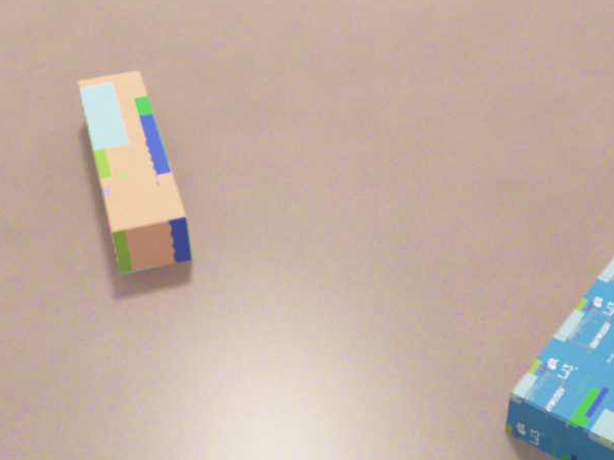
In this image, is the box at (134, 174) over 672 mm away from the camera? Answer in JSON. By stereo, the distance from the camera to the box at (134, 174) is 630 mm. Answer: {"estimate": false}
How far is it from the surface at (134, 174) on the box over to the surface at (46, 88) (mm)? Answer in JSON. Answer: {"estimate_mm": 180}
